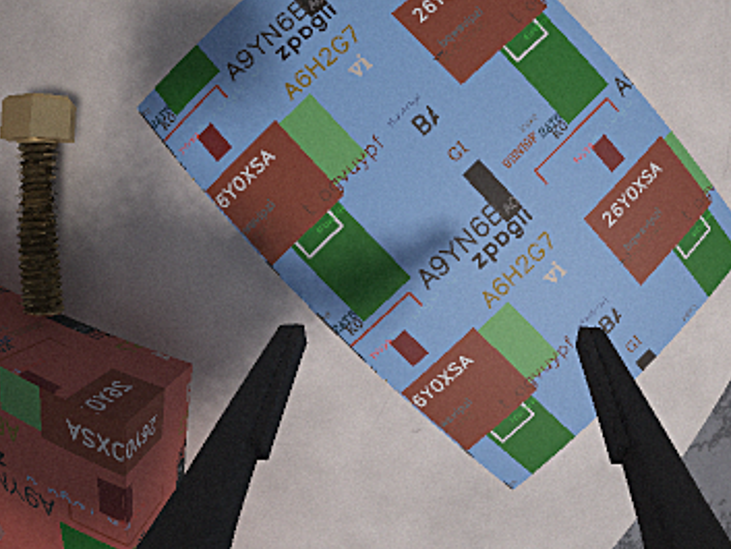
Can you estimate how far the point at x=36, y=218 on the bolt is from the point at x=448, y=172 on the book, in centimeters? 16.6 cm
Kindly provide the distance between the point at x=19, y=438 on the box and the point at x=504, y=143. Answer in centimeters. 20.9 cm
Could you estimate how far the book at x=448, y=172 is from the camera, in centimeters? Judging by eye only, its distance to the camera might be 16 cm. 17 cm
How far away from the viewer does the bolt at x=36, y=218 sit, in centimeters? 17.3 cm
